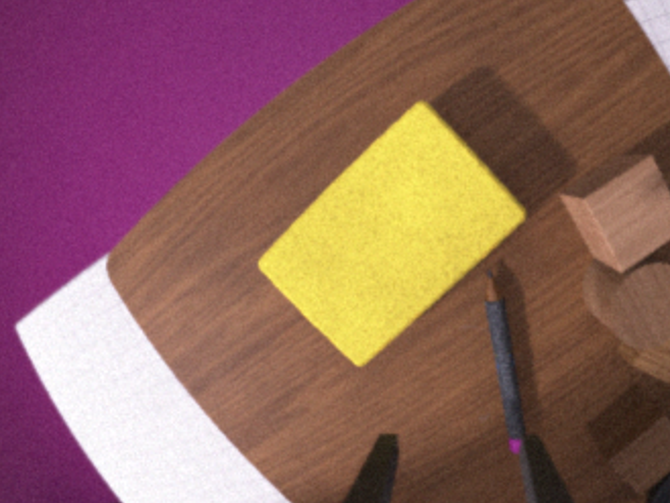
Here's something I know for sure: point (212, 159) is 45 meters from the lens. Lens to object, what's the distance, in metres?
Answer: It looks closer to 0.239 meters, so I'd double-check that 45 meters.
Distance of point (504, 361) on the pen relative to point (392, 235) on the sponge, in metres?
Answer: 0.091 meters
